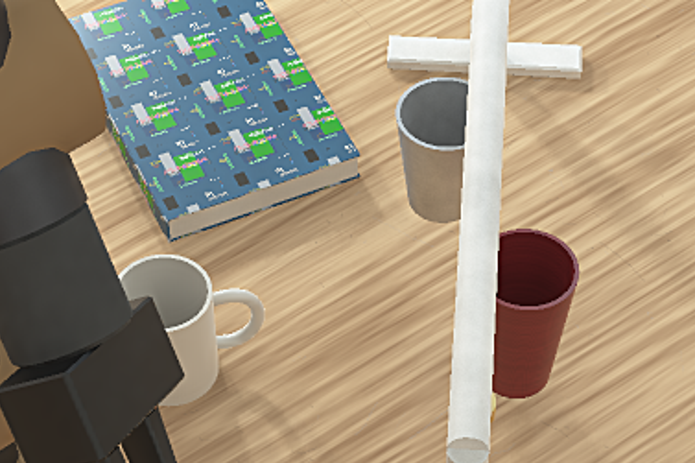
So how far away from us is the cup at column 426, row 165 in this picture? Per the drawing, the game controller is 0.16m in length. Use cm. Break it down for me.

Physical size ≈ 10.2 cm
Endpoints: (432, 78), (432, 220)
Apparent size = 220 − 78 = 142 px
Focal length ≈ 2040 px
Depth = focal length × physical size / apparent size = 2040 × 10.2 / 142 = 146.5 cm
